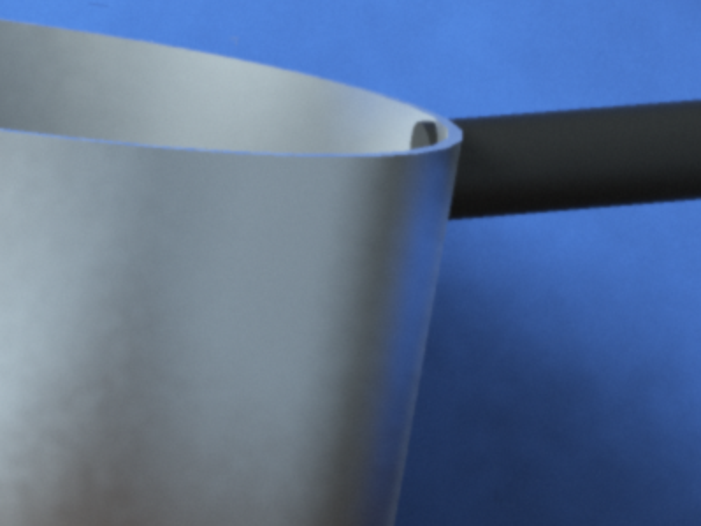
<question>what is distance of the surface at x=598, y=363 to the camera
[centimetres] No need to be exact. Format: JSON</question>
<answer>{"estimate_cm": 97}</answer>
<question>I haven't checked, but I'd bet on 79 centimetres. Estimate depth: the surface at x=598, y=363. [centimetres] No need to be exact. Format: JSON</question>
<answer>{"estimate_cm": 97}</answer>
